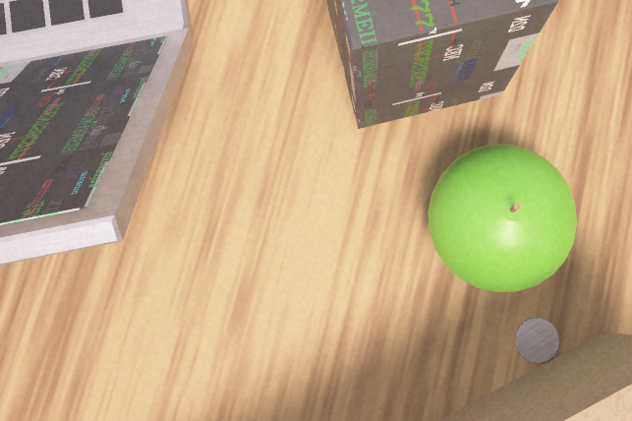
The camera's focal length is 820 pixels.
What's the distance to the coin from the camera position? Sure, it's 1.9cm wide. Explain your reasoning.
Real span ~ 1.9 cm (as stated)
Opposite edges: (515, 340), (558, 340)
Span in the image = 558 - 515 = 43 px
Depth = focal length * real span / span in the image = 820 * 1.9 / 43 = 36.2 cm
